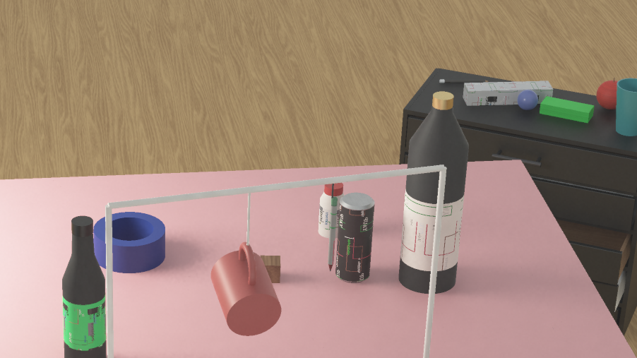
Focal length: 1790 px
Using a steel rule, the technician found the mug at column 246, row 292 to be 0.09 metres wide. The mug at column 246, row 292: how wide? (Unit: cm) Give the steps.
True size ≈ 9.0 cm (as stated)
Answer: 9.0 cm
